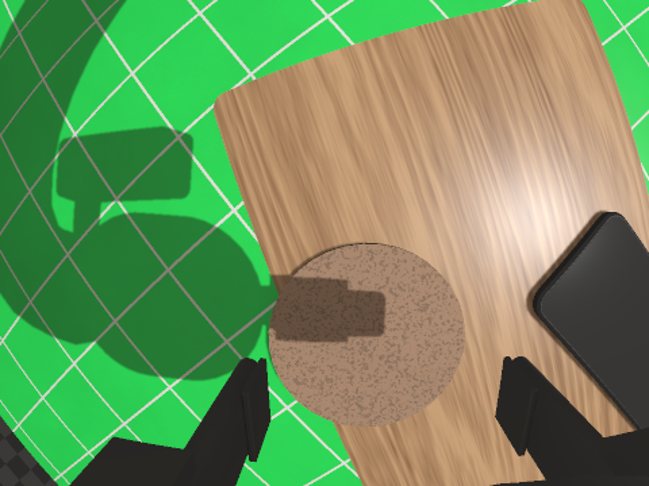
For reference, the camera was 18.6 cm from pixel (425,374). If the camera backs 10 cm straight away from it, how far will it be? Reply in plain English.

It works out to 28.6 cm.

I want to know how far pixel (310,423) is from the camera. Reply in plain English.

It's 19.7 cm away.

